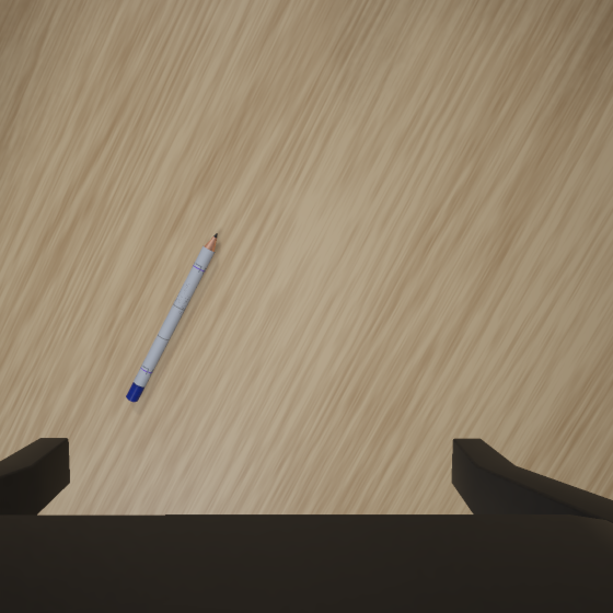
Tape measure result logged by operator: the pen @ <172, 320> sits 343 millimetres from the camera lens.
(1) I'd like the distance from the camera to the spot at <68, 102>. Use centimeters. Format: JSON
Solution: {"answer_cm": 34.2}
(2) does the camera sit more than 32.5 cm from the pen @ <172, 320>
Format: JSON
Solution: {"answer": true}
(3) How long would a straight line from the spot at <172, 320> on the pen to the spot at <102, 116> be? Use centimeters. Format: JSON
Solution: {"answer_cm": 14.7}
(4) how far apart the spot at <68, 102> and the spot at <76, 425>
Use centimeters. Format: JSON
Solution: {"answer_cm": 22.7}
